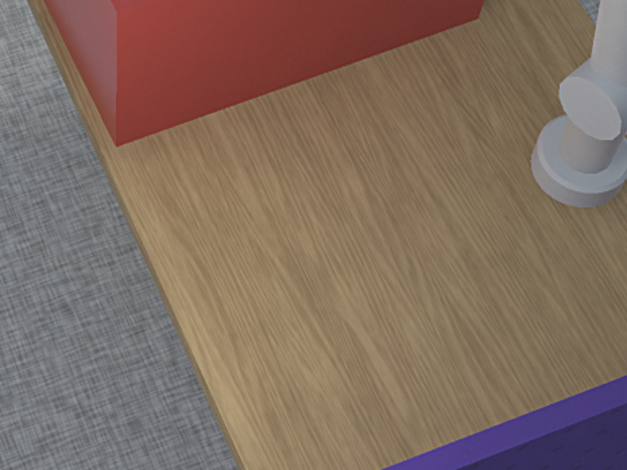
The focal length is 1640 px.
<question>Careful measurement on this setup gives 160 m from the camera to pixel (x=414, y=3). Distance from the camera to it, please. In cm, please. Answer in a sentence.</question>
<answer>Roughly 160 cm. The 160 m figure must have the wrong number or unit.</answer>
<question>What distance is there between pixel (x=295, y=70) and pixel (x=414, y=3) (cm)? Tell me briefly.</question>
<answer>Roughly 13 cm in a straight line.</answer>
